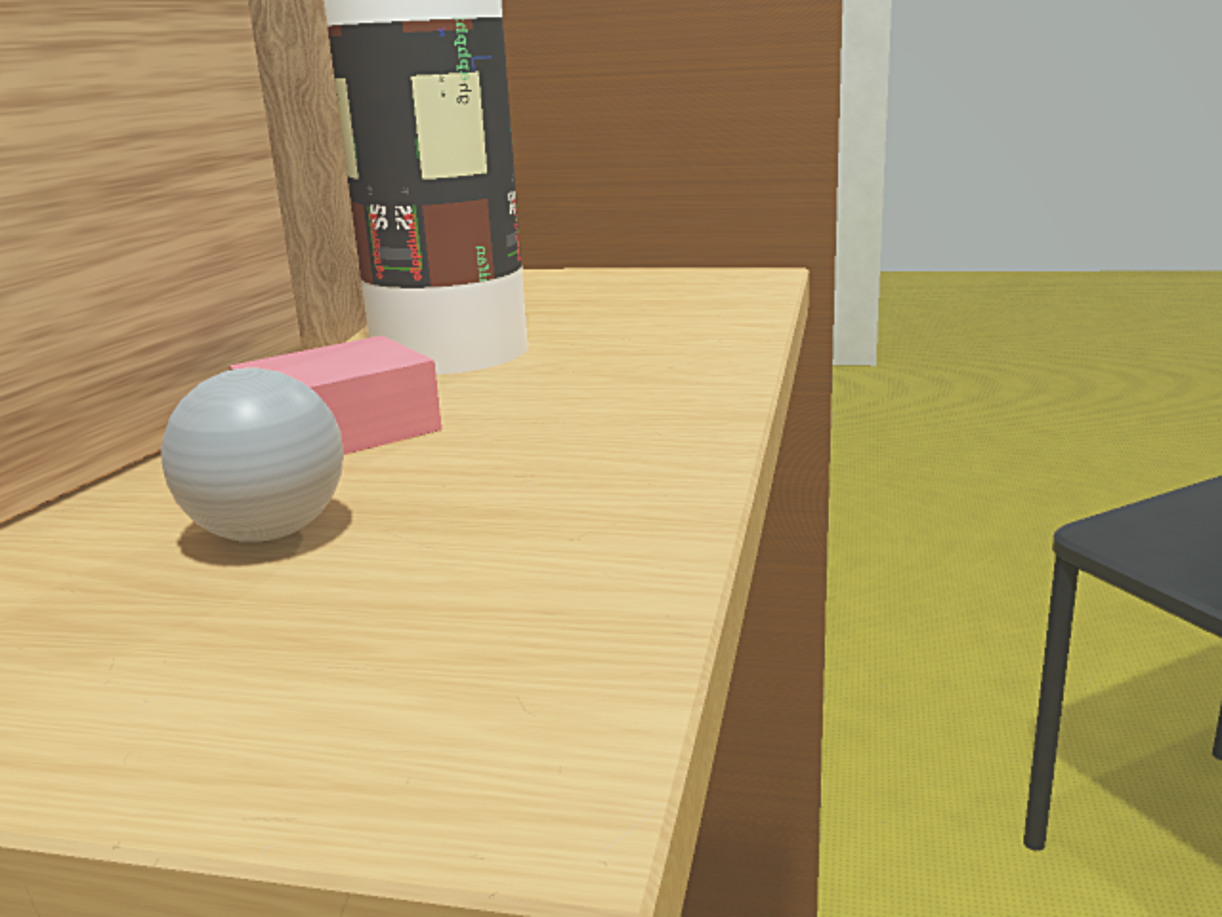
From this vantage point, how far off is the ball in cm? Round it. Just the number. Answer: 31
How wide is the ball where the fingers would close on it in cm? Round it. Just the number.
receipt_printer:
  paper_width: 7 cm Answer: 5
